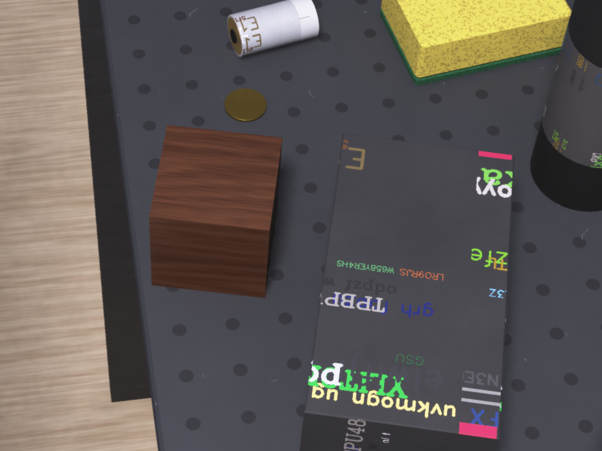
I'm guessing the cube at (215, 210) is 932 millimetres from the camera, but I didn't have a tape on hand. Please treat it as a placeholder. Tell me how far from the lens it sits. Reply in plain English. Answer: 804 millimetres.
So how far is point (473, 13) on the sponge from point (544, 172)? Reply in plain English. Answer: roughly 110 millimetres
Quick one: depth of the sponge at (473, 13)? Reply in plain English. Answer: Roughly 934 millimetres from the viewpoint.
